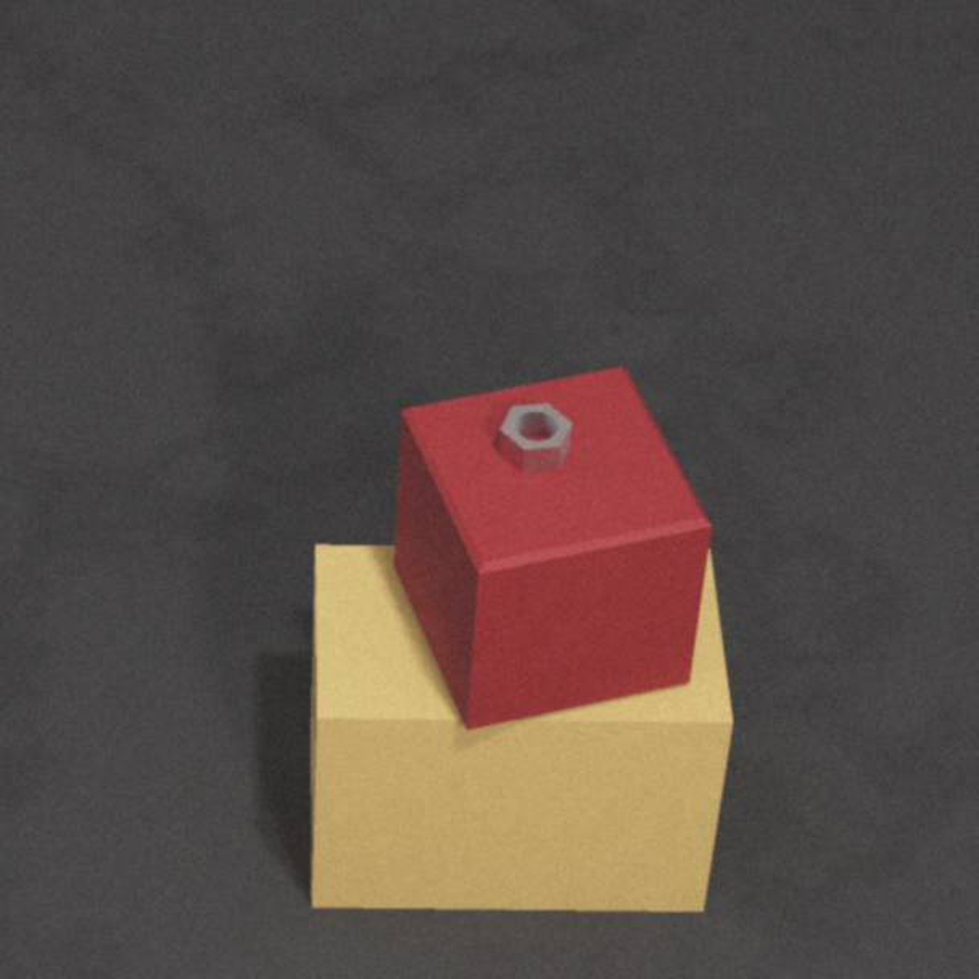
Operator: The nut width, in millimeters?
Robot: 14mm
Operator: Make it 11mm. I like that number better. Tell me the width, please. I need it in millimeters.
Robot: 14mm
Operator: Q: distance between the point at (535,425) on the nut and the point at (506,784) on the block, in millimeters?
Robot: 80mm
